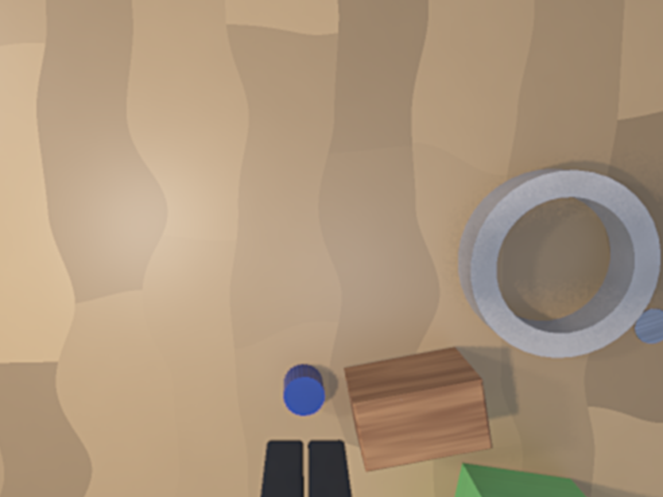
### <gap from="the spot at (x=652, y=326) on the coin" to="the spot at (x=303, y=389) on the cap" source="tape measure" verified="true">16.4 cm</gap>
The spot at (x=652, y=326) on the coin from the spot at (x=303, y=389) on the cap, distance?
16.4 cm

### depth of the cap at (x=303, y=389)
25.4 cm

